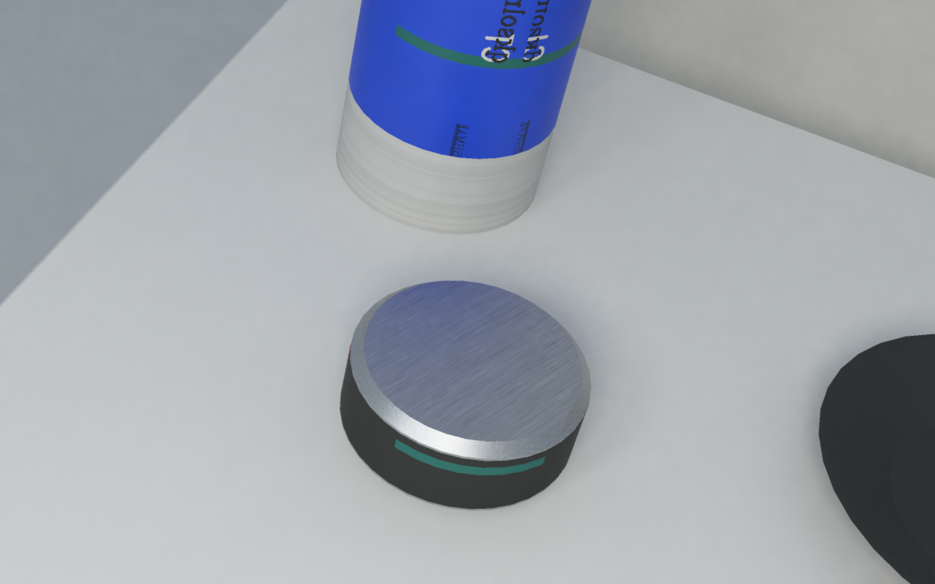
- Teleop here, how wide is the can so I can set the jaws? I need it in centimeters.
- I'd say 8.2 centimeters.
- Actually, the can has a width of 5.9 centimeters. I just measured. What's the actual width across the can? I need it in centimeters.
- 5.9 centimeters
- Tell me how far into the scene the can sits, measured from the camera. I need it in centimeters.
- It's 36.9 centimeters away.
